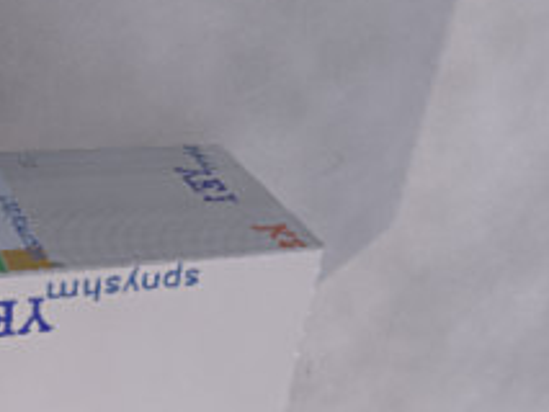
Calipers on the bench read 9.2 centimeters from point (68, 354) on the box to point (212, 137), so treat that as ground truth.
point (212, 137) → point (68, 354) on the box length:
9.2 centimeters
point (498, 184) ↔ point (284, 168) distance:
9 centimeters
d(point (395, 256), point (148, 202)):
12.7 centimeters
